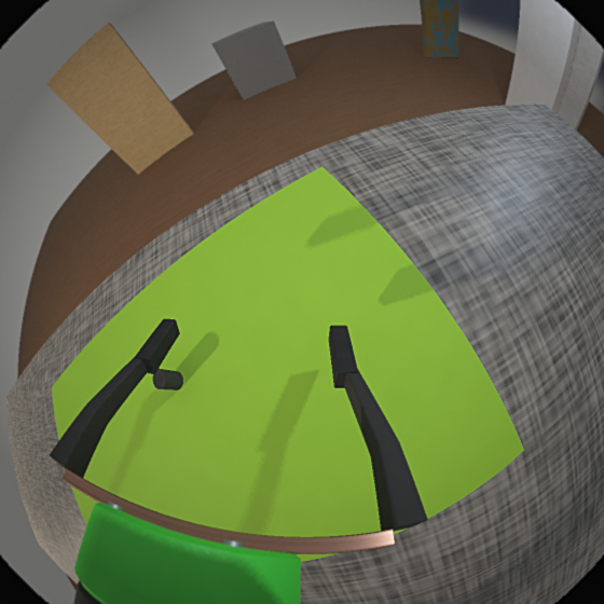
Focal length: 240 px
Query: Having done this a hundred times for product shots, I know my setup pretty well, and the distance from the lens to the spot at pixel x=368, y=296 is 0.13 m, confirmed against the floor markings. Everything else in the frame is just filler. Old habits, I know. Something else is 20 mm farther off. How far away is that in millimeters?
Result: 150 mm
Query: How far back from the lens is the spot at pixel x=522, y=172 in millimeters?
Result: Around 123 mm
